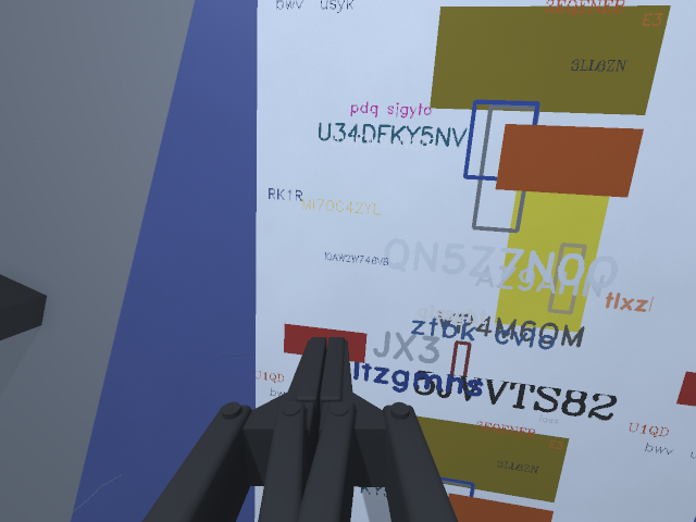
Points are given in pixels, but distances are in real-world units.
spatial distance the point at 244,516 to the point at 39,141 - 138 cm.
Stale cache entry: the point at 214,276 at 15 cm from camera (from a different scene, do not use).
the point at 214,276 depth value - 16 cm.
